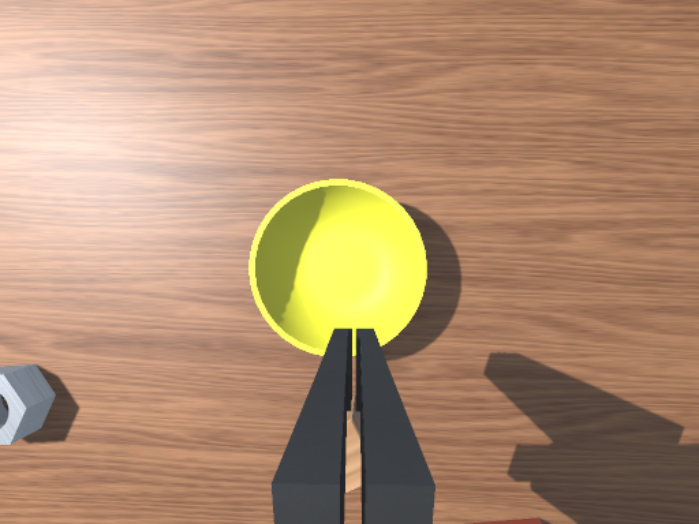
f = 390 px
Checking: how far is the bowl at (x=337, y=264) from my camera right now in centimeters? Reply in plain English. About 21.9cm.
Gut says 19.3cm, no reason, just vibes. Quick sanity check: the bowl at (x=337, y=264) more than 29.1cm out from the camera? No.
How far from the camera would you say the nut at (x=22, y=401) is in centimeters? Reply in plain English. 21.4cm from the camera.
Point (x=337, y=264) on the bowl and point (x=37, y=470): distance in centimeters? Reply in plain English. 21.9cm
